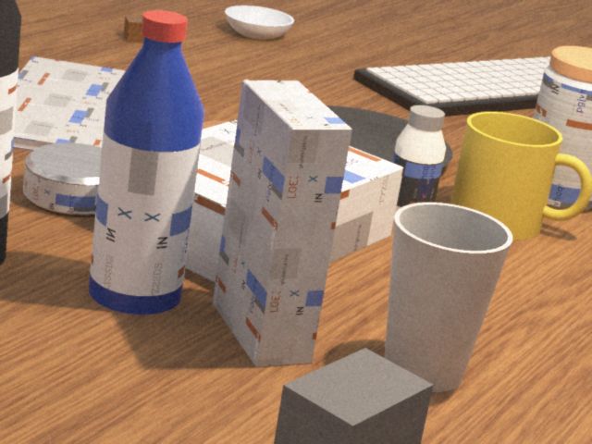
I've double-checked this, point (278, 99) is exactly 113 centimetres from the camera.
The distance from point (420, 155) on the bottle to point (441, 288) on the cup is 37 centimetres.
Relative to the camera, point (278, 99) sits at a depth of 113 centimetres.
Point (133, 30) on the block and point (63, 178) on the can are 65 centimetres apart.
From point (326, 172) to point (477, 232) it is 16 centimetres.
